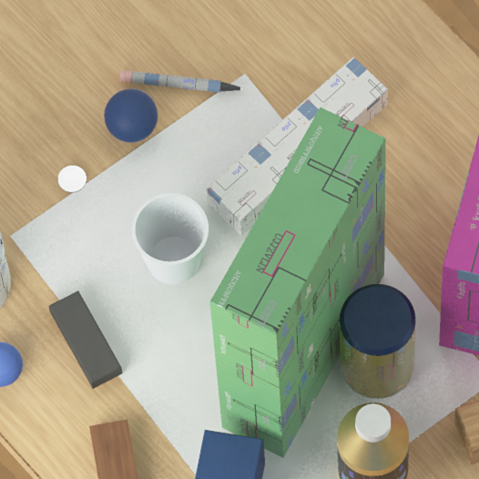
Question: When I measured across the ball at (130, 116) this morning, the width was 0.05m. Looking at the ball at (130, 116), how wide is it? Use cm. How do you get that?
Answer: True size ≈ 5.0 cm (given)
No estimate is needed, so the answer is 5.0 cm.
